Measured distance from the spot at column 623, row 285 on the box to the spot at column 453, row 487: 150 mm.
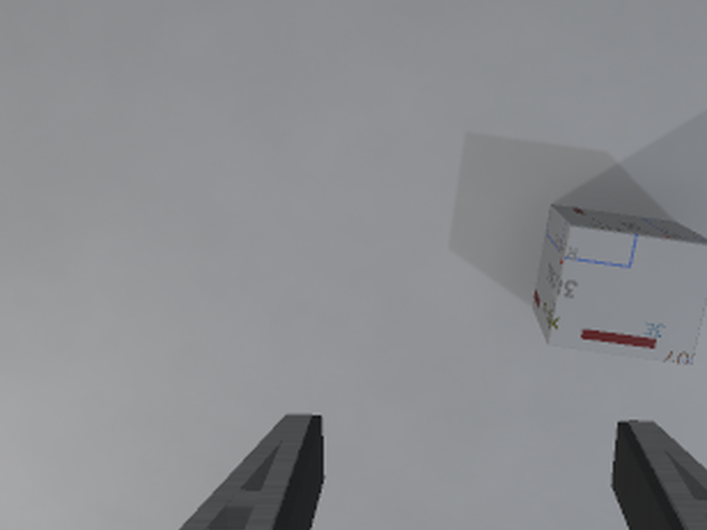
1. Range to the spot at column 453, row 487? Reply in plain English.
338 mm.
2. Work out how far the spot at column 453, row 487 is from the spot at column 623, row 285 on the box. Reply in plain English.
You said it's 150 mm.
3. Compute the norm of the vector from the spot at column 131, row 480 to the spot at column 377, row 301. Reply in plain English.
I get 164 mm.
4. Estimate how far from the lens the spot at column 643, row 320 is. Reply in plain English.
251 mm from the camera.
